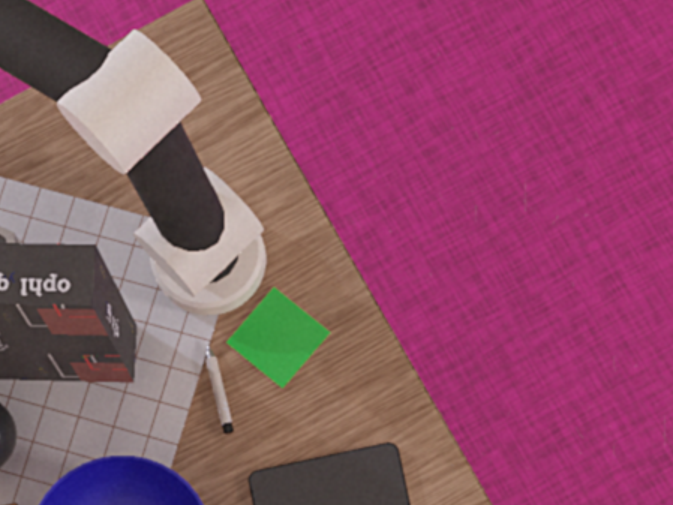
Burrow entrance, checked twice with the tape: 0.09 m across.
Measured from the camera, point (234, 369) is 3.11 m away.
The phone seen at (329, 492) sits 3.06 m from the camera.
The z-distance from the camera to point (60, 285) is 2.84 m.
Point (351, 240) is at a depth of 4.02 m.
